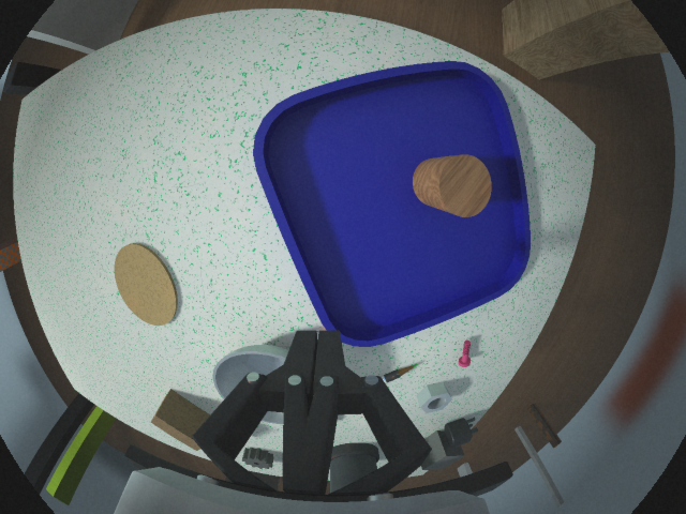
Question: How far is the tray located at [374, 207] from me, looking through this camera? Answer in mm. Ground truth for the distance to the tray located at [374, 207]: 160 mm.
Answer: The depth is 160 mm.

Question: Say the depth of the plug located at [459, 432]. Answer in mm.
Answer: 236 mm.

